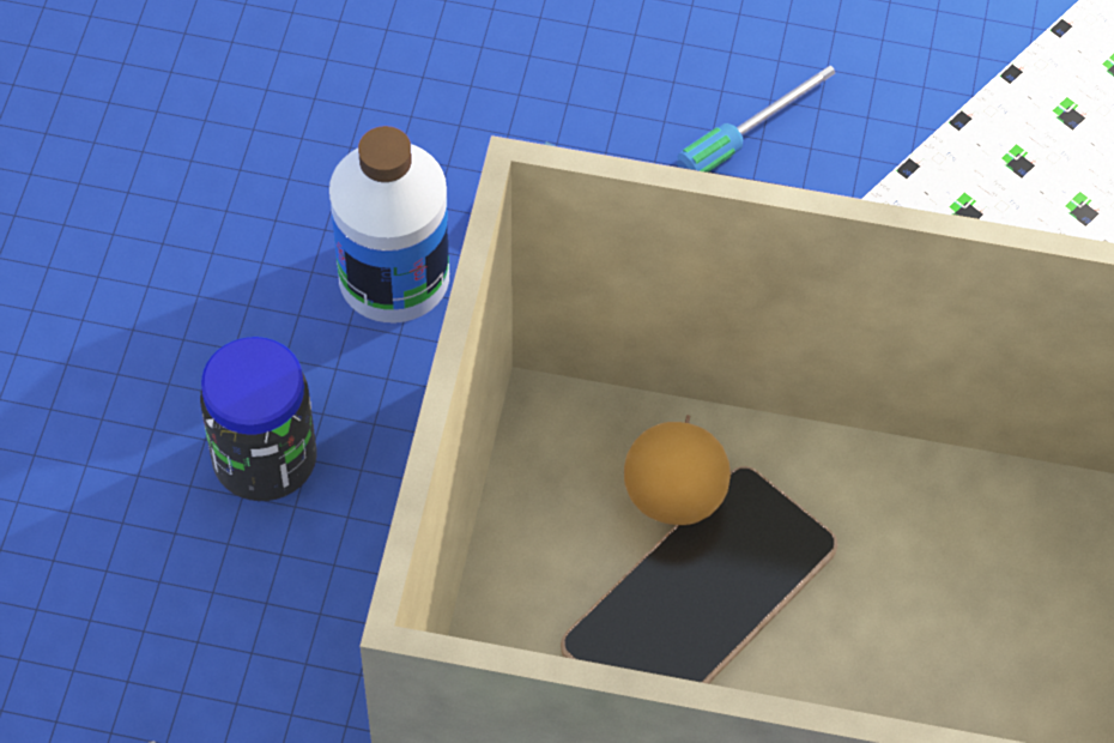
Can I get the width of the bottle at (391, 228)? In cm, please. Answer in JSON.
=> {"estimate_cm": 7}
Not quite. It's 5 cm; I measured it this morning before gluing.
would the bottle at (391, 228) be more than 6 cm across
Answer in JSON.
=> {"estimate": false}
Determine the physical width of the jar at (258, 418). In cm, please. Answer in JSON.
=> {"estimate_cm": 4}
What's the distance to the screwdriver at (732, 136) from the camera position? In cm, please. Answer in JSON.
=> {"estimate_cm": 132}
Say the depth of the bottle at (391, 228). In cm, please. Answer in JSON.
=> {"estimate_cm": 122}
